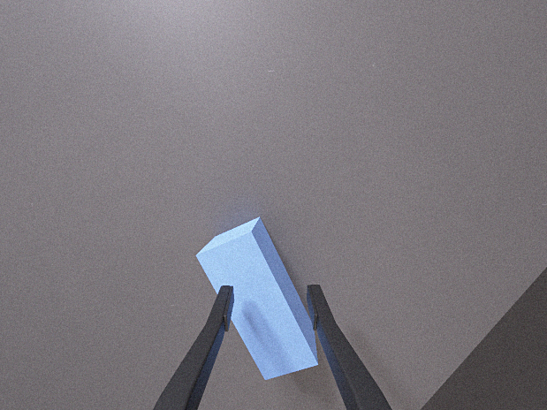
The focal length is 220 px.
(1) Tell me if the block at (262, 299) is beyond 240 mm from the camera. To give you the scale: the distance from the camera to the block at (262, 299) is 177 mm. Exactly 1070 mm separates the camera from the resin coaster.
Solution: no
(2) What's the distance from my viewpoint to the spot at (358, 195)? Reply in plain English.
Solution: The depth is 197 mm.
